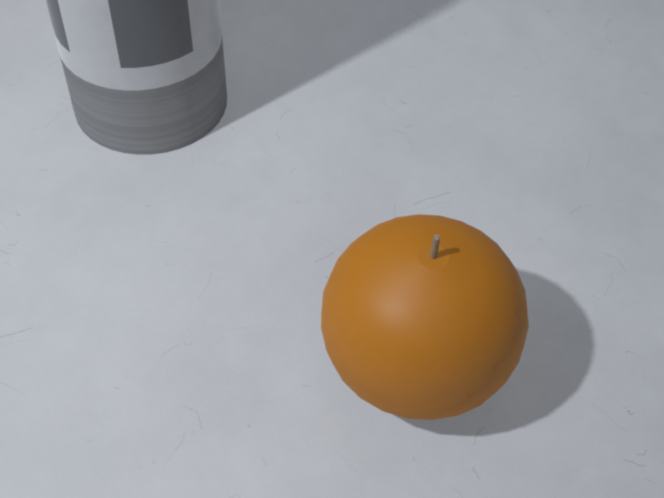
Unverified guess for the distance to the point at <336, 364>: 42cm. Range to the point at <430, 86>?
The depth is 48.6cm.

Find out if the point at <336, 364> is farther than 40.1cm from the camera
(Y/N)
N

